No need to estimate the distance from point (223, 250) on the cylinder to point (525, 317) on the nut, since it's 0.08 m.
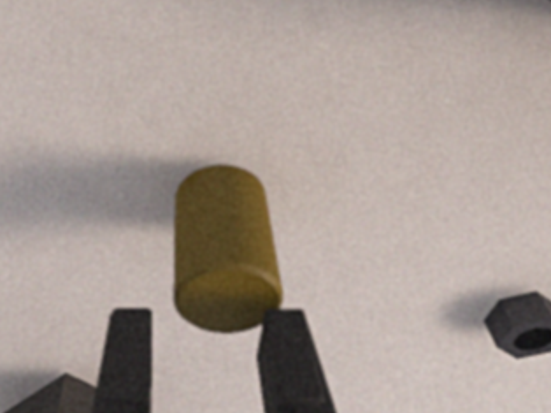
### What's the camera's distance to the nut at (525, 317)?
0.137 m

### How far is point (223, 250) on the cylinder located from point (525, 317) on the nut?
0.08 m

